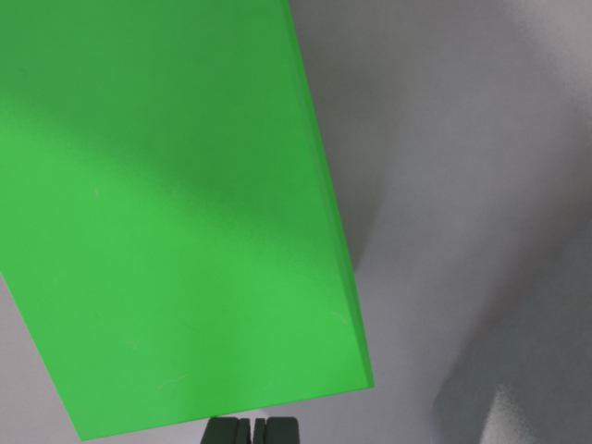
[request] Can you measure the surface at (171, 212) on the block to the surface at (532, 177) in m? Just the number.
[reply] 0.071
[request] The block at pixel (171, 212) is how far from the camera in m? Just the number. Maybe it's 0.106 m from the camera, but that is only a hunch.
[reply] 0.053
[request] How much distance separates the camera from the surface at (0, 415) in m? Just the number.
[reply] 0.11
